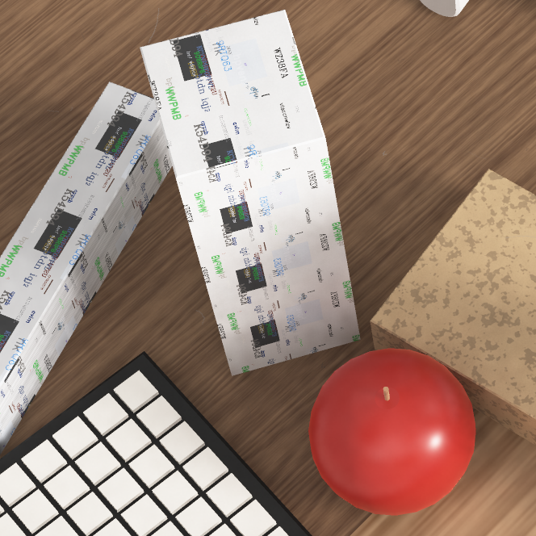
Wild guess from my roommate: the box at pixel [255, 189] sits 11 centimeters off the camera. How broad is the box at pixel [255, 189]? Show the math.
Depth ≈ 109.7 cm
Edges: (186, 211), (331, 171)
Apparent size = √((331 - 186)² + (211 - 171)²) = 150 px
Focal length ≈ 2410 px
Physical size = depth · apparent size / focal length = 109.7 · 150 / 2410 = 6.8 cm
